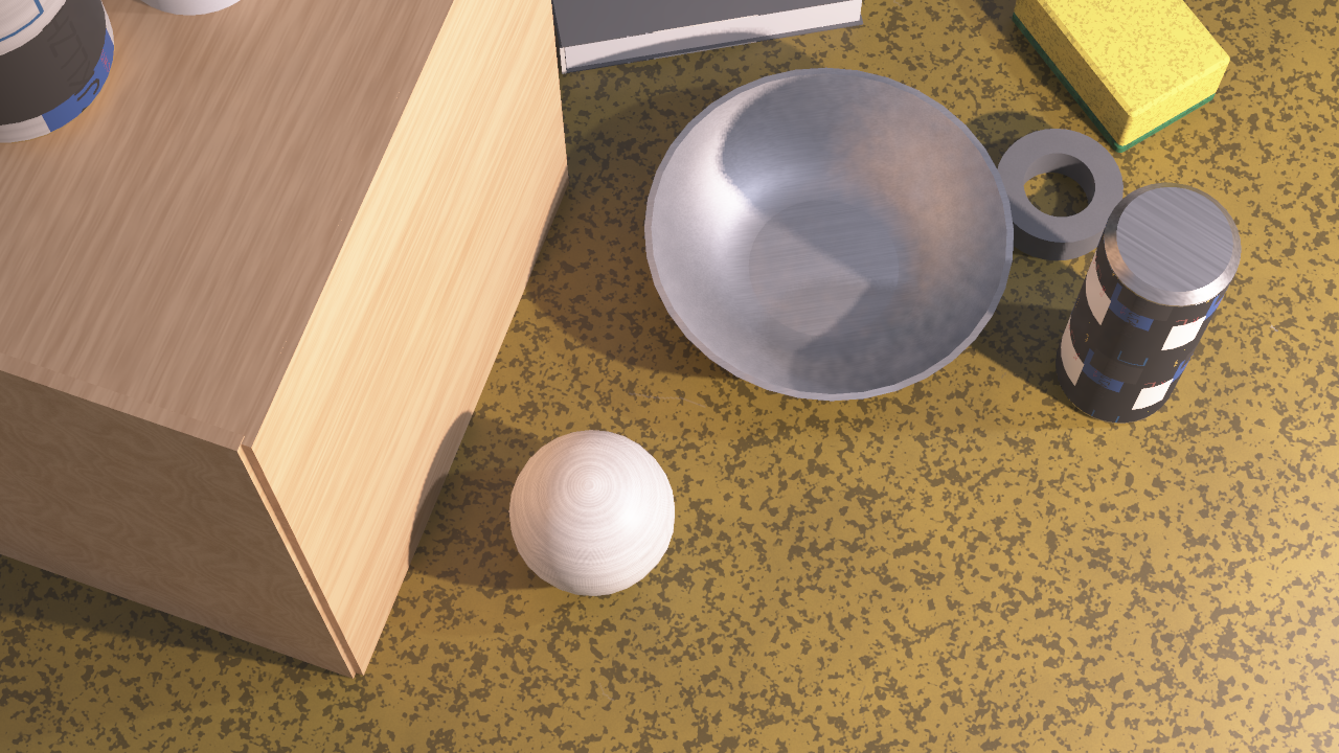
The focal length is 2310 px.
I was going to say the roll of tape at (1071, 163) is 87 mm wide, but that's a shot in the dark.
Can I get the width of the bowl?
159 mm, roughly.

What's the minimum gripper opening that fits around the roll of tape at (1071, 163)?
Roughly 52 mm.

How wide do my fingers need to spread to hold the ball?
About 67 mm.

